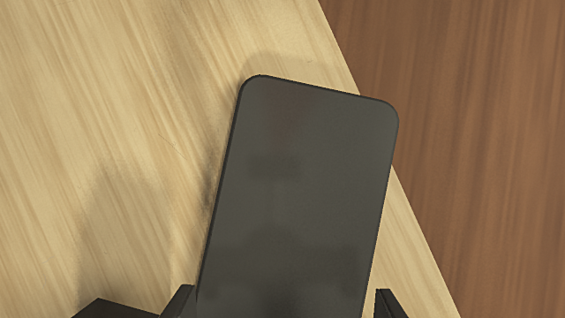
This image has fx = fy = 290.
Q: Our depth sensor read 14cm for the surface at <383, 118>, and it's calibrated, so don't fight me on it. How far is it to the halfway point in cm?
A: 7
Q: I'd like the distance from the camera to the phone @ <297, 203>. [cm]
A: 13.8
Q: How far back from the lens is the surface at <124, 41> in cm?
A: 14.6
